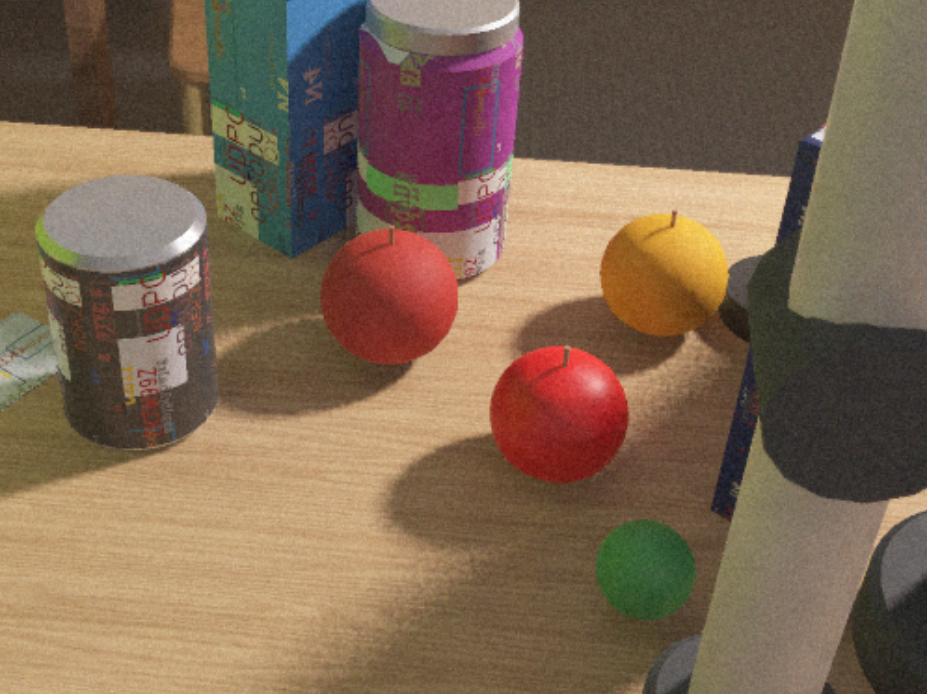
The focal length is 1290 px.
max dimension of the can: 12.6 cm
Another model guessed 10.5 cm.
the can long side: 12.6 cm
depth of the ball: 50.3 cm
